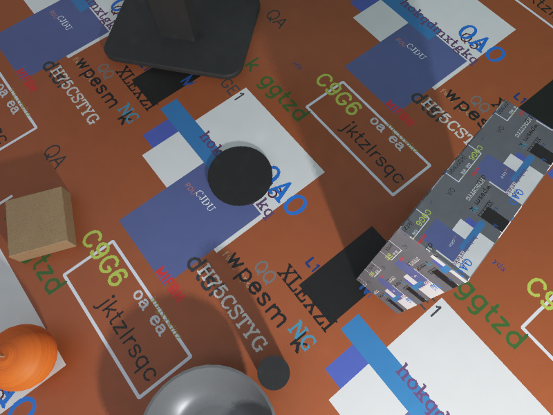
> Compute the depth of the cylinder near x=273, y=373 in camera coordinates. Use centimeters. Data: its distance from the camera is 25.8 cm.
25.8 cm
